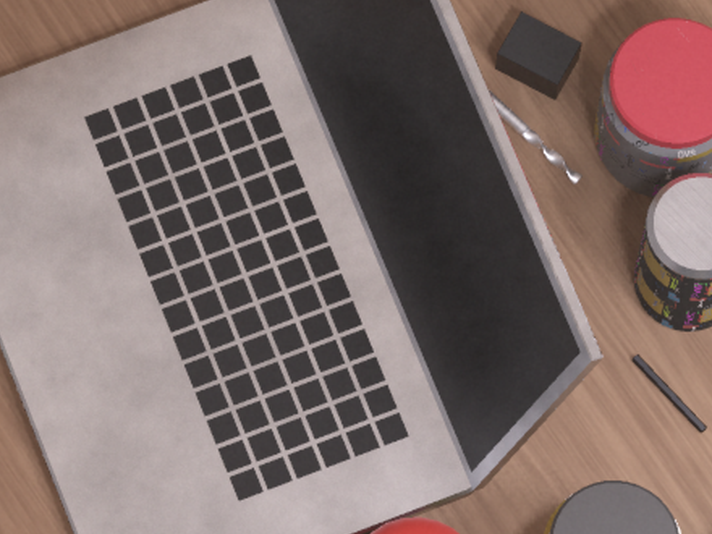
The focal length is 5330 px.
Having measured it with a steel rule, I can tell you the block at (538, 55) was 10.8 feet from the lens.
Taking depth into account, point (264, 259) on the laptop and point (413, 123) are 0.5 feet apart.
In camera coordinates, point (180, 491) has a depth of 10.6 feet.
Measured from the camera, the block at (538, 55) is 10.8 feet away.
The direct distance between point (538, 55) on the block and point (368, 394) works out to 0.8 feet.
